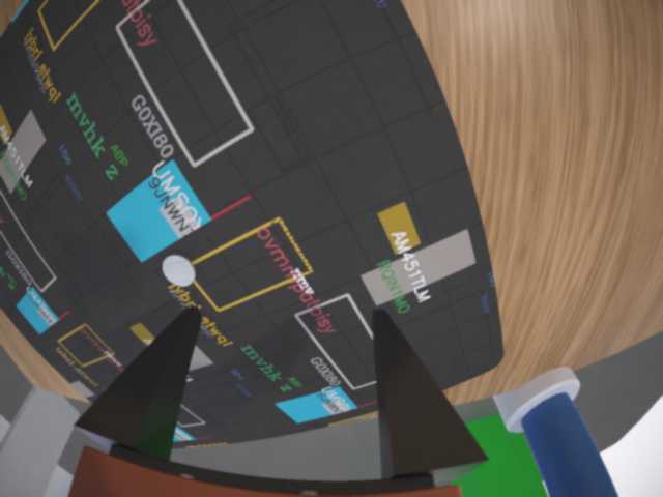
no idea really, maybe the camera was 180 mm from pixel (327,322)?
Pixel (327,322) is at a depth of 181 mm.
